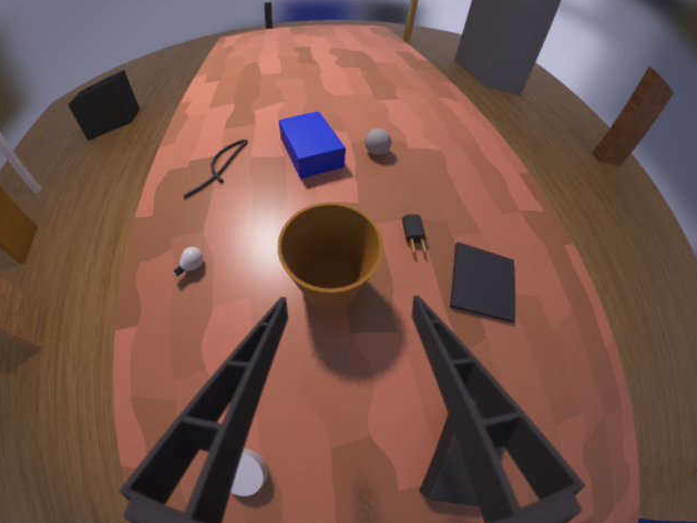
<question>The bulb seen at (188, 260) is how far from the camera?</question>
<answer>265 mm.</answer>
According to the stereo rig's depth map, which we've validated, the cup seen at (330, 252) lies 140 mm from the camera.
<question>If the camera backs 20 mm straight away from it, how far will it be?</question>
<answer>160 mm.</answer>
